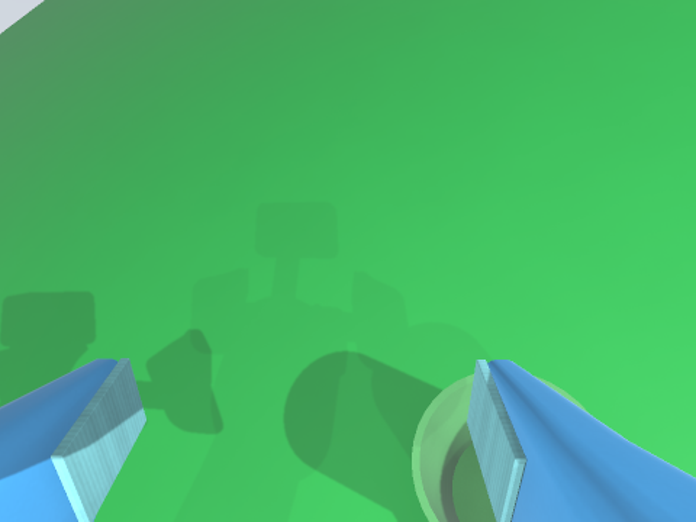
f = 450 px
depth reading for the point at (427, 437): 18 centimeters.
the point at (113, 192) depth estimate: 52 centimeters.
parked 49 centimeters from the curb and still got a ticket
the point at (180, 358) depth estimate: 35 centimeters.
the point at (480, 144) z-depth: 37 centimeters.
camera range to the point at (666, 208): 29 centimeters.
